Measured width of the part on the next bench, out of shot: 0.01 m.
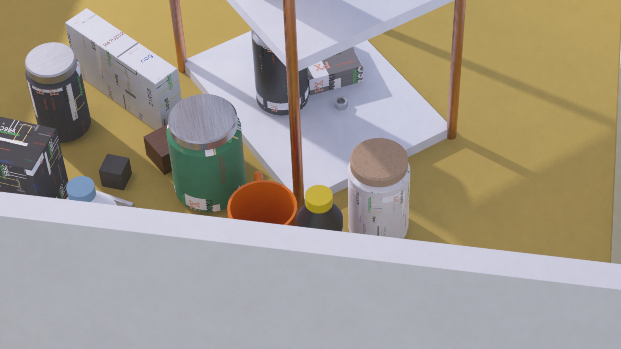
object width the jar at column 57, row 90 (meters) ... 0.06
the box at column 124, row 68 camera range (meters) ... 1.76
